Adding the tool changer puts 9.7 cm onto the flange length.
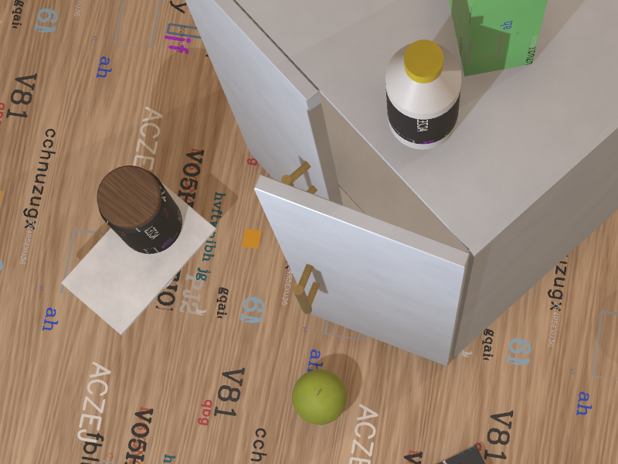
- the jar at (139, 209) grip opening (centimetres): 7.9
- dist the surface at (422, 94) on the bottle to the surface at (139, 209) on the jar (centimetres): 59.9
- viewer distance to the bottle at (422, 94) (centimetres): 97.2
